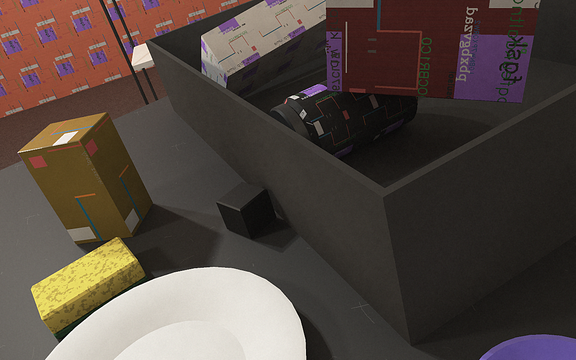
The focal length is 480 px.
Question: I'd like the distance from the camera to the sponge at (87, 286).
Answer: 409 millimeters

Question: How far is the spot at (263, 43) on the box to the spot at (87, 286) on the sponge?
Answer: 355 millimeters

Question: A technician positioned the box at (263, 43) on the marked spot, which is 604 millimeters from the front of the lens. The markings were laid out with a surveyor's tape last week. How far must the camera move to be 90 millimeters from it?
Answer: 514 millimeters

